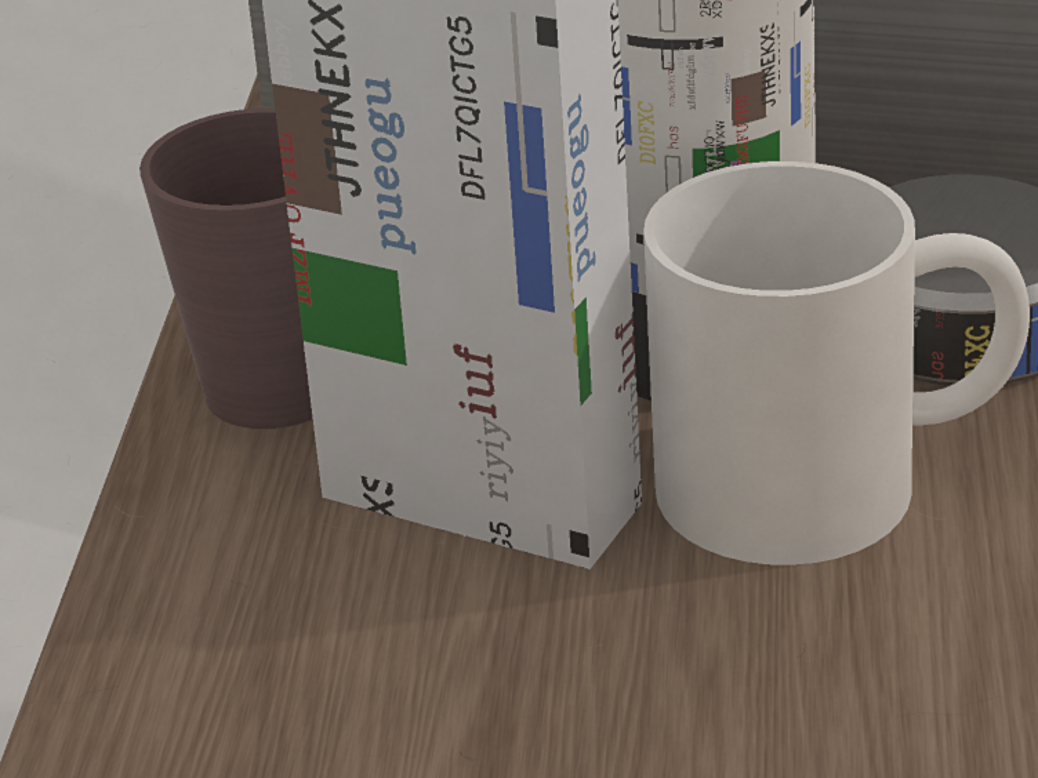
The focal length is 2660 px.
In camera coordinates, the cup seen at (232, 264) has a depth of 82 centimeters.
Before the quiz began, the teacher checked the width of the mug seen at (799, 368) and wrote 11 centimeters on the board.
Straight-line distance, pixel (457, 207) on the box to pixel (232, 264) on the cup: 10 centimeters.
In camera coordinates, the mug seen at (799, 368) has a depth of 72 centimeters.
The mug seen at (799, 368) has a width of 11 centimeters.
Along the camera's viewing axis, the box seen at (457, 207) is 72 centimeters out.
